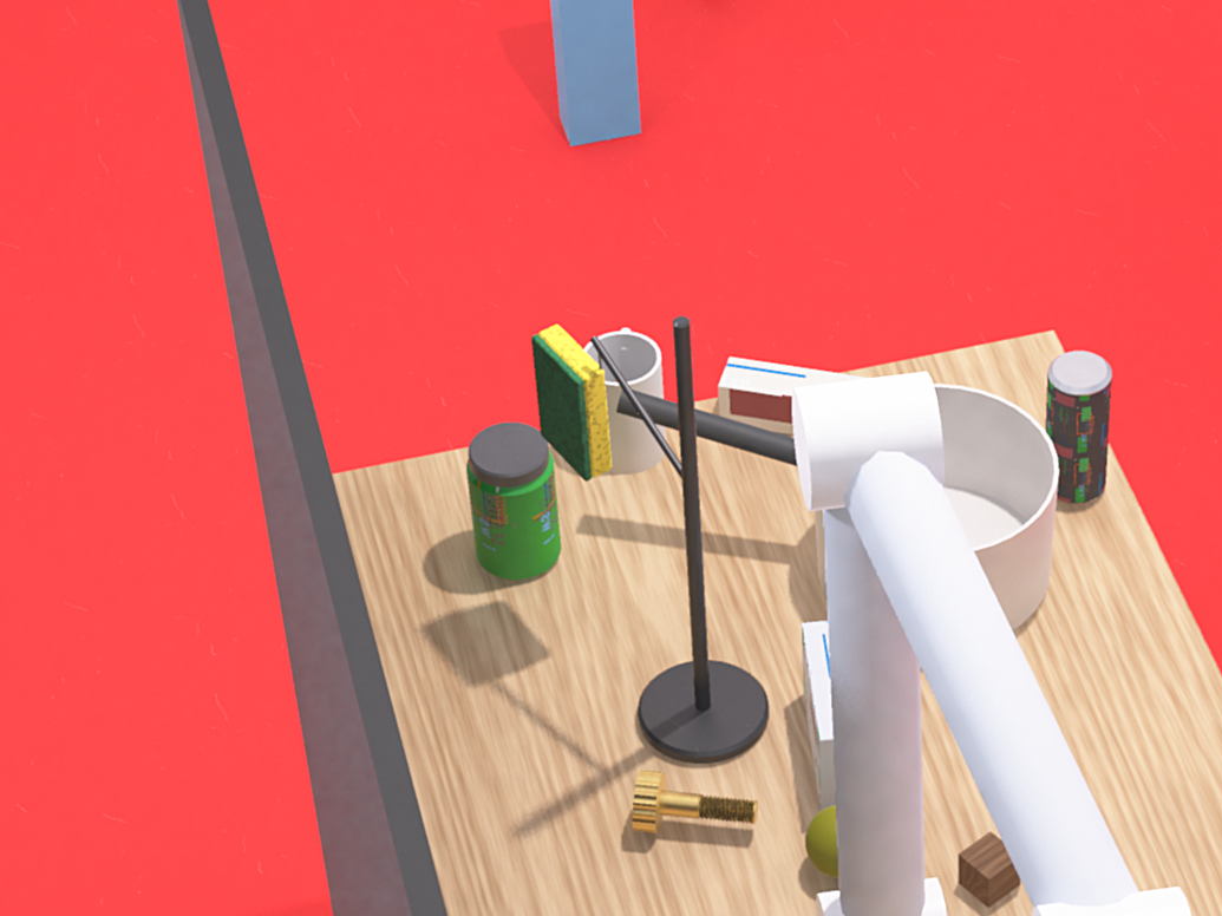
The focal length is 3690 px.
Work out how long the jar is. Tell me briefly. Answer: around 13 cm
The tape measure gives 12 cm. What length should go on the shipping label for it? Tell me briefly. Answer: 12 cm.
